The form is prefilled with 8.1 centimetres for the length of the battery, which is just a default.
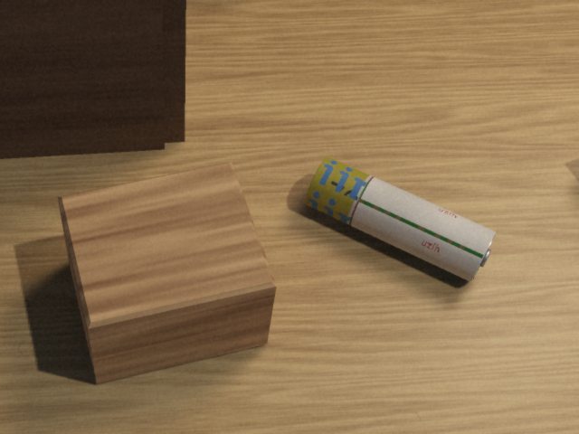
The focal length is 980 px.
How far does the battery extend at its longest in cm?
I make the battery about 7.1 centimetres.
